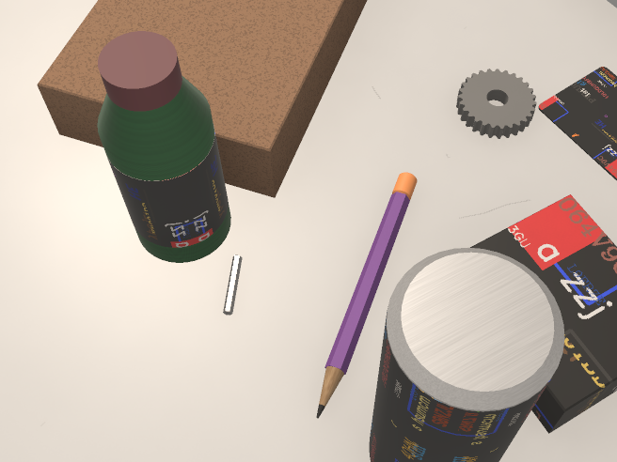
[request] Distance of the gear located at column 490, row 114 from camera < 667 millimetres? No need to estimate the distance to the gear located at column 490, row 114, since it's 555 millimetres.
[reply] Yes.
